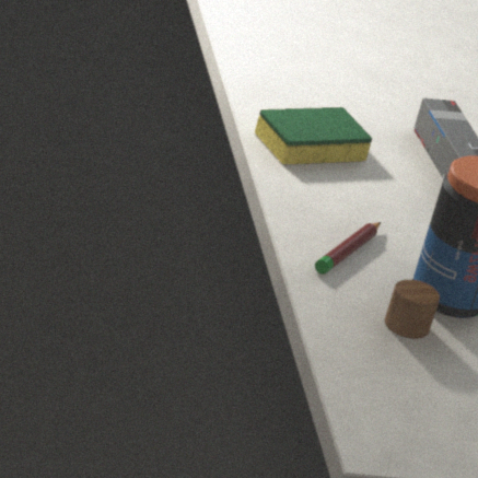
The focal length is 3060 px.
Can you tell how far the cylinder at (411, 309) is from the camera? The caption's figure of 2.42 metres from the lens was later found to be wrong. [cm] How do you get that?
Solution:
Actual span ≈ 4.5 cm
Opposite edges: (389, 302), (433, 315)
Span in pixels = √((433 − 389)² + (315 − 302)²) = 46 px
Distance = focal length × actual span / span in pixels = 3060 × 4.5 / 46 = 299.3 cm
